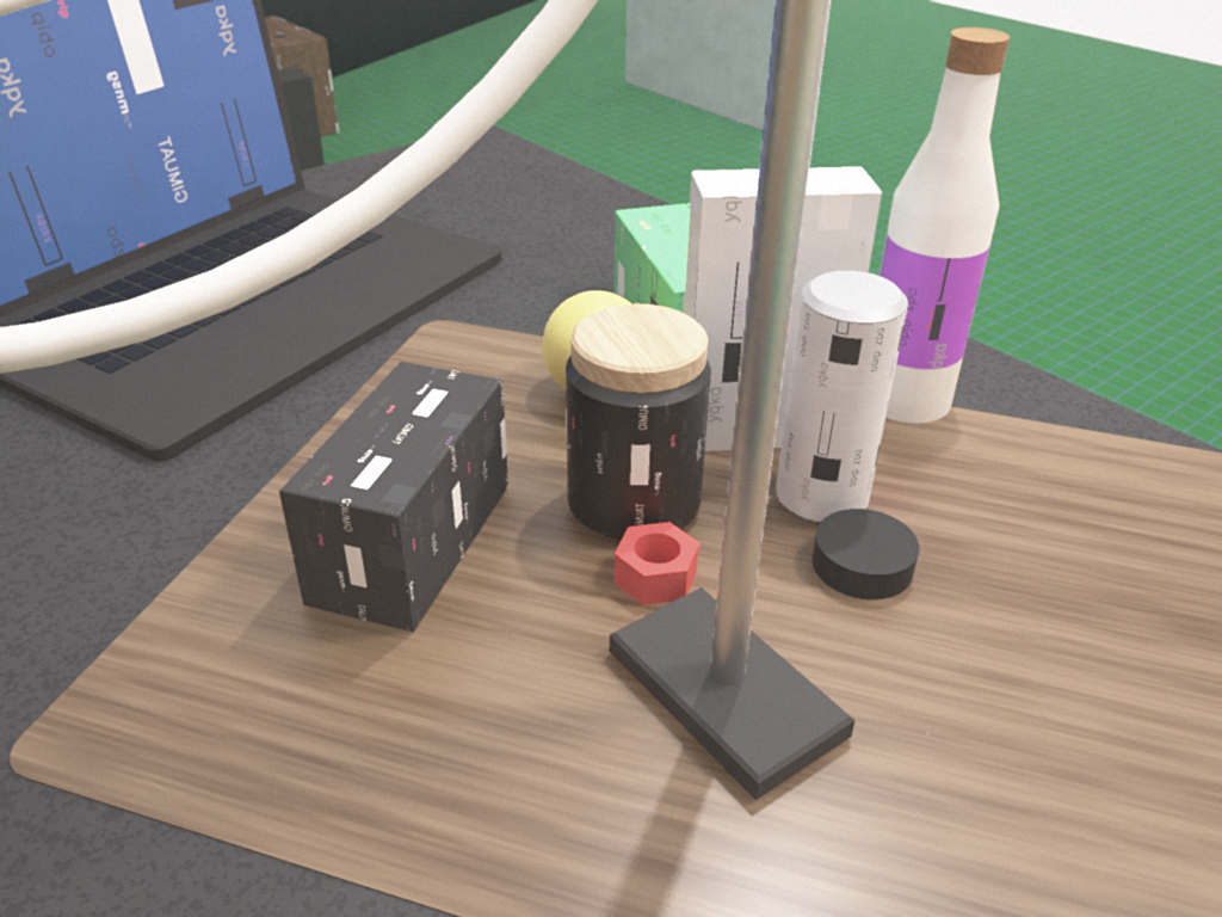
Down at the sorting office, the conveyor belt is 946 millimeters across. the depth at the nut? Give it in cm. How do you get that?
Real size ≈ 4.1 cm
Endpoints: (615, 564), (696, 564)
Size in pixels = 696 − 615 = 81 px
Focal length ≈ 1050 px
Distance = focal length × real size ÷ size in pixels = 1050 × 4.1 ÷ 81 = 53.1 cm
